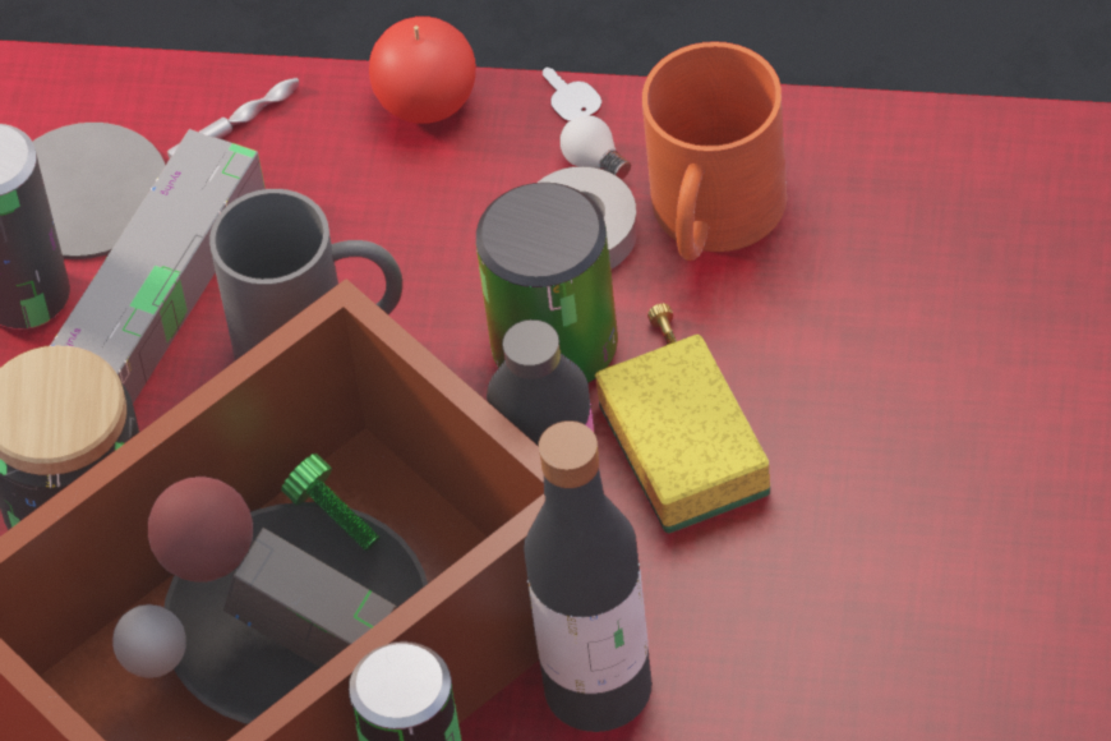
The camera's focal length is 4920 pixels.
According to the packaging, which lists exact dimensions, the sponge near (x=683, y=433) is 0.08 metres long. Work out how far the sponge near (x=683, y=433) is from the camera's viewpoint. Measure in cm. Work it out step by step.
Actual span ≈ 8.0 cm, as given
Endpoints: (643, 355), (724, 512)
Span in pixels = sqrt((724 - 643)^2 + (512 - 355)^2) = 177 px
Distance from the camera = focal length * actual span / span in pixels = 4920 * 8.0 / 177 = 222.4 cm
